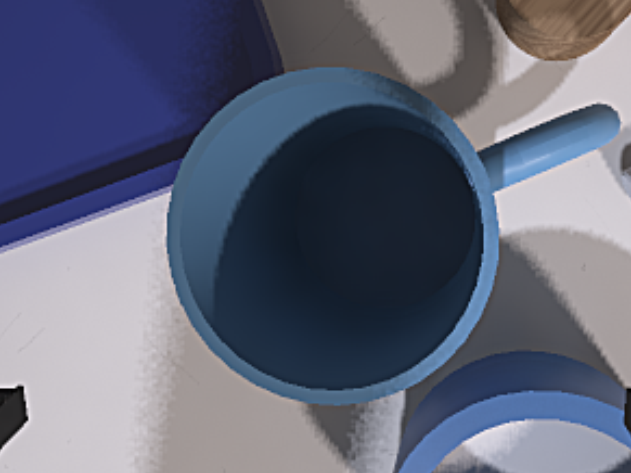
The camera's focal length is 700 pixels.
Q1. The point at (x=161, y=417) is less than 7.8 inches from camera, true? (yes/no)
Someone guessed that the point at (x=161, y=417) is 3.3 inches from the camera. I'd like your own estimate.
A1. no

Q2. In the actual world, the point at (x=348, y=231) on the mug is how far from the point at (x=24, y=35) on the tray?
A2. approx. 5.4 inches

